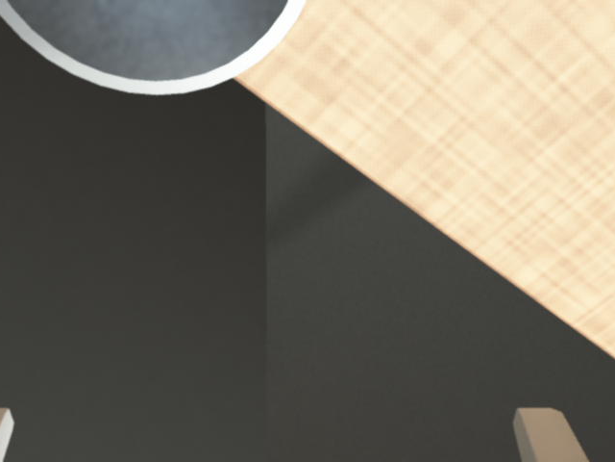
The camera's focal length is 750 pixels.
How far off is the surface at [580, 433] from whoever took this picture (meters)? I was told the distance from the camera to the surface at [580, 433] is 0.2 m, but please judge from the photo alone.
~1.818 m
